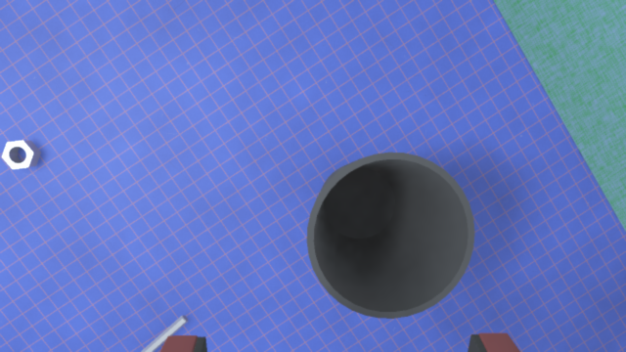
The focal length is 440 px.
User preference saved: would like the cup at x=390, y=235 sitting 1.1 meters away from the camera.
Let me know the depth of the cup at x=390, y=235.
0.27 meters
